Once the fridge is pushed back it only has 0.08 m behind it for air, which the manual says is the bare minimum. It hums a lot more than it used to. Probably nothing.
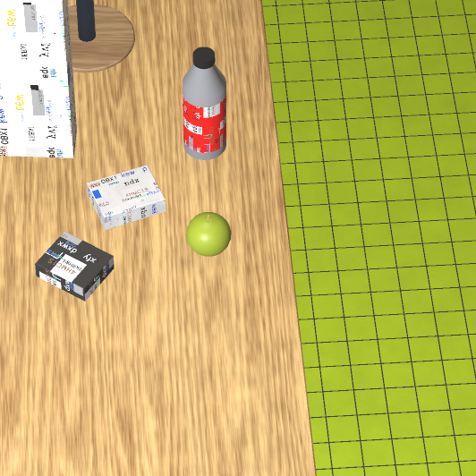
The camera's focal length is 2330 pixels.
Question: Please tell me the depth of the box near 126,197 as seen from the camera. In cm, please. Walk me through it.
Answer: Real span ≈ 9.3 cm
Edges: (94, 207), (158, 187)
Span in the image = √((158 − 94)² + (207 − 187)²) = 67 px
Depth = focal length × real span ÷ span in the image = 2330 × 9.3 ÷ 67 = 323.4 cm
